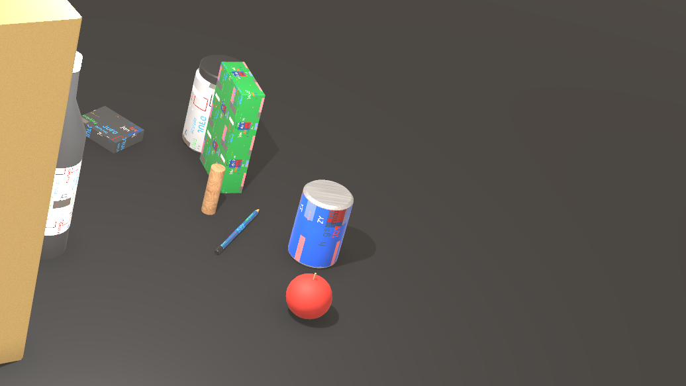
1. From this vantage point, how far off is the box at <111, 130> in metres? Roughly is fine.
approximately 2.7 meters
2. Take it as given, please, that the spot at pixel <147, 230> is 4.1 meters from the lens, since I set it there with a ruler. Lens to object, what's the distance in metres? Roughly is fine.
4.1 meters
